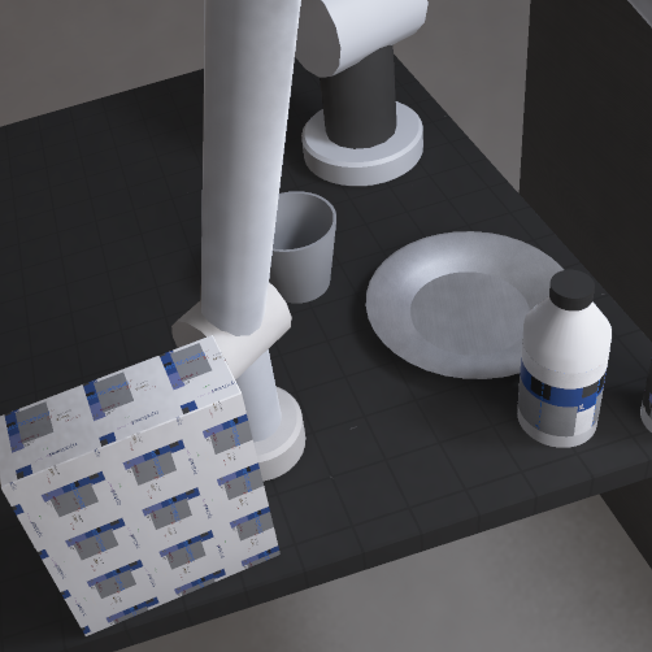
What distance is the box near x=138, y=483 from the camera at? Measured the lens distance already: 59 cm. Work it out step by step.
Depth ~ 59.0 cm (given)
No estimate is needed, so the answer is 59.0 cm.
